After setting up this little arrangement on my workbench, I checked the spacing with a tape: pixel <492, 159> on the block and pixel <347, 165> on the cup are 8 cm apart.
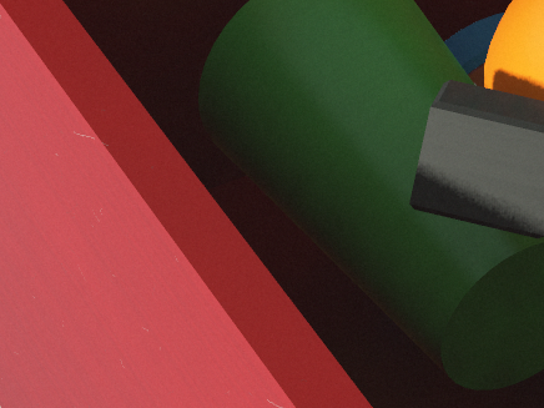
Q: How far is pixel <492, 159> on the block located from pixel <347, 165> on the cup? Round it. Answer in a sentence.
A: The direct distance between pixel <492, 159> on the block and pixel <347, 165> on the cup works out to 8 cm.
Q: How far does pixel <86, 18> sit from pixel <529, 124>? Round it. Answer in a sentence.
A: Taking depth into account, pixel <529, 124> and pixel <86, 18> are 18 cm apart.
